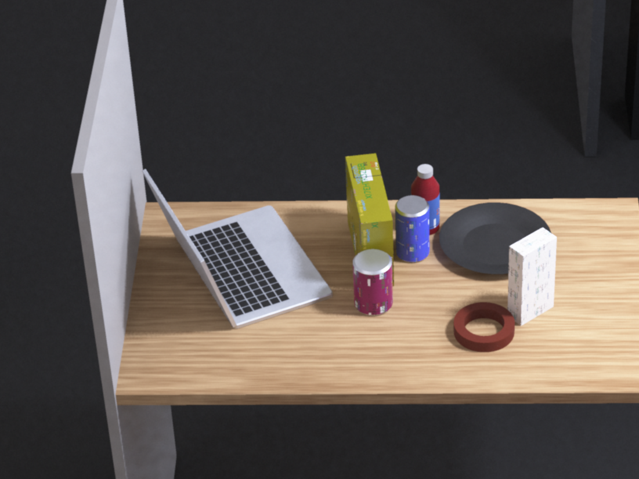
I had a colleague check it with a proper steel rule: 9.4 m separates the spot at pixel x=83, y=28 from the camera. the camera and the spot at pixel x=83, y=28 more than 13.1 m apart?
No.
